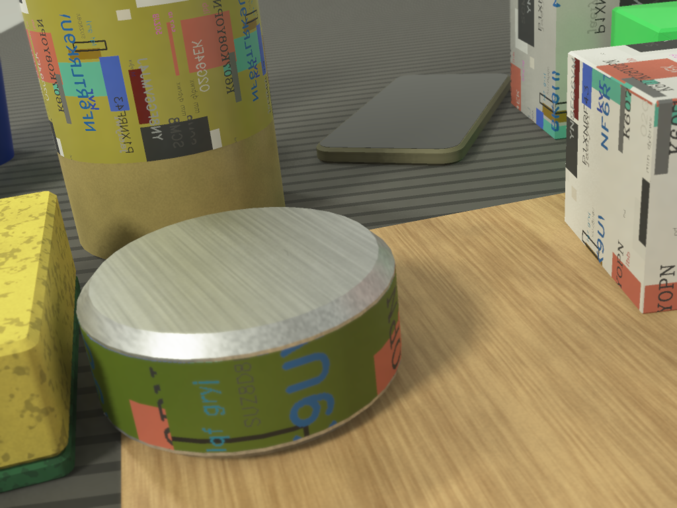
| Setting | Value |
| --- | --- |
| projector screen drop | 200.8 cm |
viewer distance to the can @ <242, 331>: 18.2 cm
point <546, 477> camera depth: 18 cm
